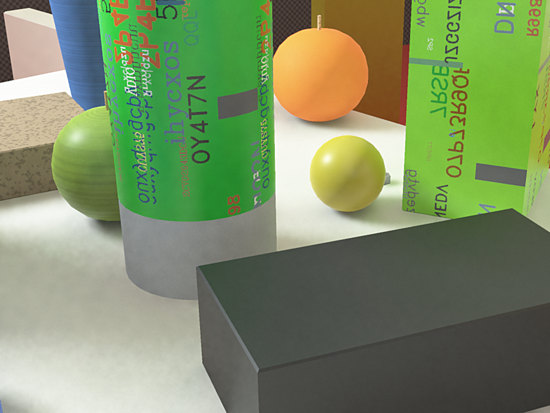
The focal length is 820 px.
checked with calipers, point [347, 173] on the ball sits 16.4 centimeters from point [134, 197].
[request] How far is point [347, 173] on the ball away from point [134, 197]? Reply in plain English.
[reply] 16.4 centimeters
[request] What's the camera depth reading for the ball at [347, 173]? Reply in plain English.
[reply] The camera is 57.5 centimeters from the ball at [347, 173].
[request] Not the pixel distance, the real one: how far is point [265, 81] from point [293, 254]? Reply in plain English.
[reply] I get 11.1 centimeters.
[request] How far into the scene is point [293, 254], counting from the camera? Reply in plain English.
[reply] The camera is 41.8 centimeters from point [293, 254].
